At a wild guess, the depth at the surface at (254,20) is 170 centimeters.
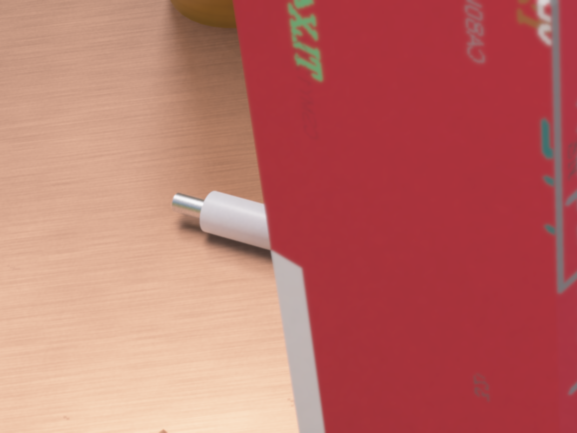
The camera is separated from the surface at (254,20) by 33.5 centimeters.
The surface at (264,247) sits 54.2 centimeters from the camera.
